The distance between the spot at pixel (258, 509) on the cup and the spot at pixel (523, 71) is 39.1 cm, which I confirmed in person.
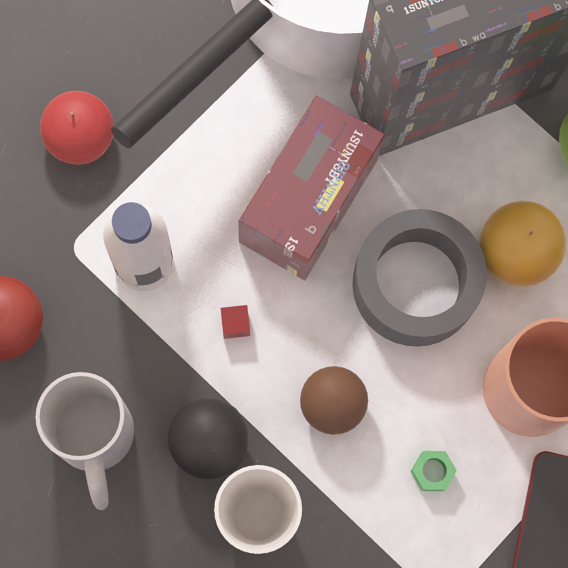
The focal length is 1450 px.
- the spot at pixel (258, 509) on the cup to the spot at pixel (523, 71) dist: 39.1 cm
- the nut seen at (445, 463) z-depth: 111.3 cm
